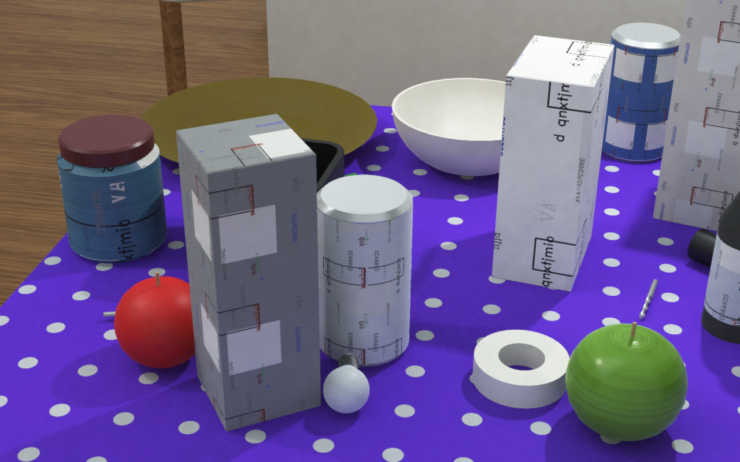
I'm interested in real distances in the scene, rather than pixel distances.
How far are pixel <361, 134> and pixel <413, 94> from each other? 66 millimeters
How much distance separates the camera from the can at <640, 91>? 1020 millimeters
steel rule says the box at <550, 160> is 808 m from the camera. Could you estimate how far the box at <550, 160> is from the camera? About 808 millimeters, going by the photo. Is 808 m a typo?
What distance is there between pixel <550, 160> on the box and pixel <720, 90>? 179 millimeters
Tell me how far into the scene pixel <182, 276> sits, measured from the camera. 871 millimeters
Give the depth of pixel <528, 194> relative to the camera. 828 millimeters
